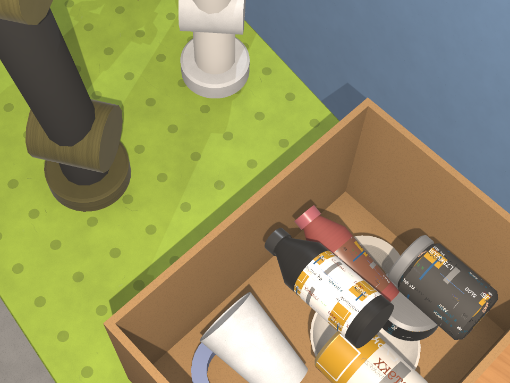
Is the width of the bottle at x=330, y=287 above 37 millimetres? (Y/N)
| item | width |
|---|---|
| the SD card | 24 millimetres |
Y
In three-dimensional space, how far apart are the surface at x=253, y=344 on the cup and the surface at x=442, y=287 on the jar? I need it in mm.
About 222 millimetres
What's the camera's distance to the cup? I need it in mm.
About 923 millimetres
